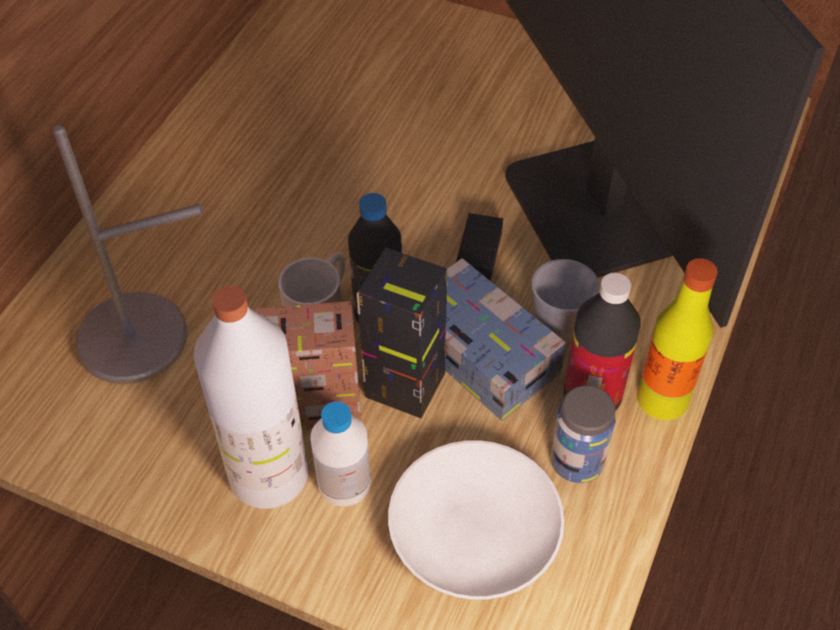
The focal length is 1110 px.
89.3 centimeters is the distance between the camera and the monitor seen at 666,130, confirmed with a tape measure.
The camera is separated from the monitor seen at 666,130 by 89.3 centimeters.
